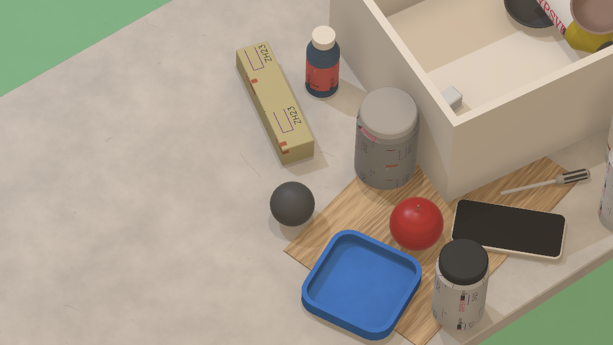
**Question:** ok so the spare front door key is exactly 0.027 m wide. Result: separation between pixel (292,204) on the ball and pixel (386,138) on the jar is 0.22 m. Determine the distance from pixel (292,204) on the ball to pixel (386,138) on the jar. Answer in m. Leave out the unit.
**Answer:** 0.22

